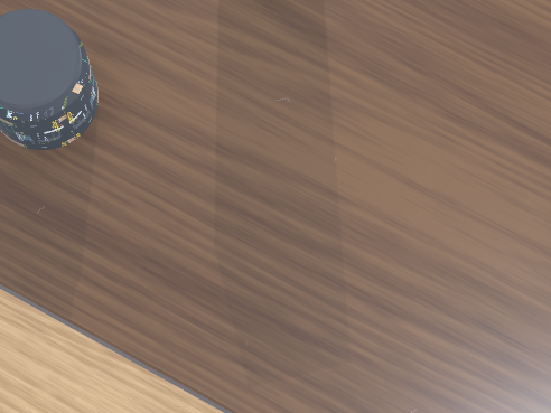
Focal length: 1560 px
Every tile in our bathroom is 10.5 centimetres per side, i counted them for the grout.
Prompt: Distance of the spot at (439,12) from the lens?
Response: ~126.7 centimetres

